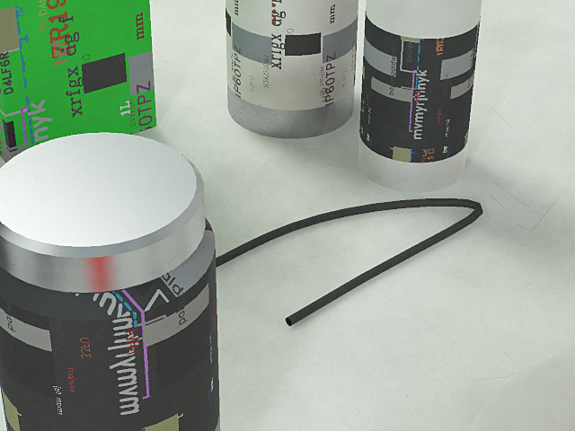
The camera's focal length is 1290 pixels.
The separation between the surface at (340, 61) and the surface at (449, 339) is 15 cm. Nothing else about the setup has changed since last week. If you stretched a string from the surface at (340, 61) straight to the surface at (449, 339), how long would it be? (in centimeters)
15 cm

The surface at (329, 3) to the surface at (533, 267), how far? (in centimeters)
about 13.7 cm

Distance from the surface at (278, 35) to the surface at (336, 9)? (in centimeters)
about 2.6 cm

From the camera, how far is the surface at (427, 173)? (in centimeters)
about 52 cm

